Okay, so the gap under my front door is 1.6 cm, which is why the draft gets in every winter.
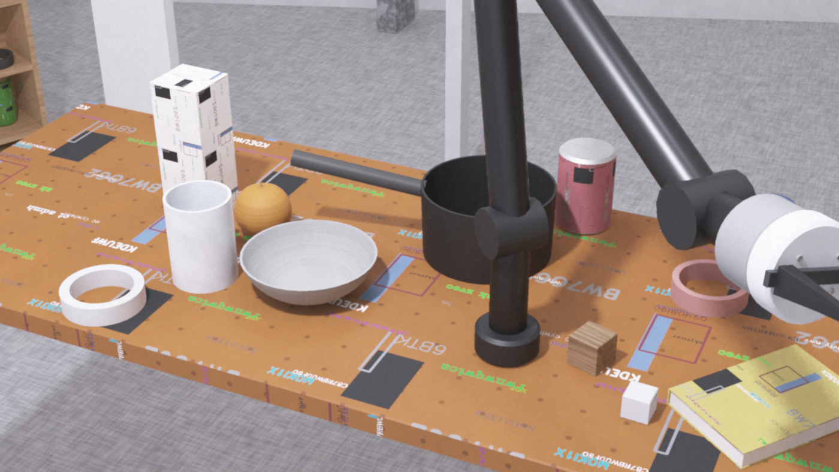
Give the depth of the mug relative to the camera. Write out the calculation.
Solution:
True size ~ 7.9 cm
Endpoints: (167, 241), (234, 232)
Apparent size = sqrt((234 - 167)**2 + (241 - 232)**2) = 68 px
Focal length ~ 1220 px
Depth = focal length * true size / apparent size = 1220 * 7.9 / 68 = 141.7 cm
